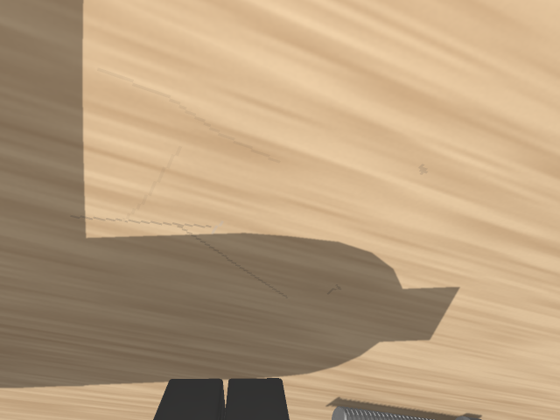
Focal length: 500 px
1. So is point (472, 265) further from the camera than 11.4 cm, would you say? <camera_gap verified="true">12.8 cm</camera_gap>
yes
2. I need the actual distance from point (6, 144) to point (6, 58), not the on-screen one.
around 1.9 cm
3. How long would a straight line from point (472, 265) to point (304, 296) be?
around 4.4 cm
